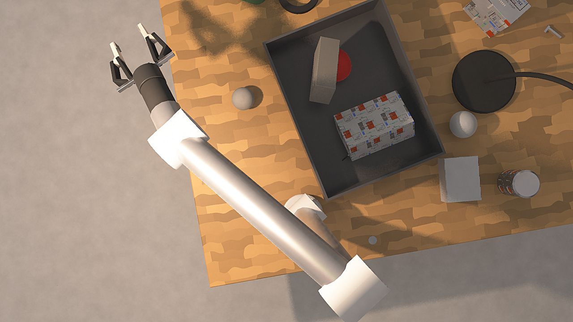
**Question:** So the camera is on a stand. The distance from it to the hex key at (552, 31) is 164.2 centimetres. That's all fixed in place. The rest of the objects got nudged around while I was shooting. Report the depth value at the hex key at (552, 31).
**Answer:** 164.2 centimetres

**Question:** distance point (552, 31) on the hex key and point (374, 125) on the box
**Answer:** Around 52 centimetres

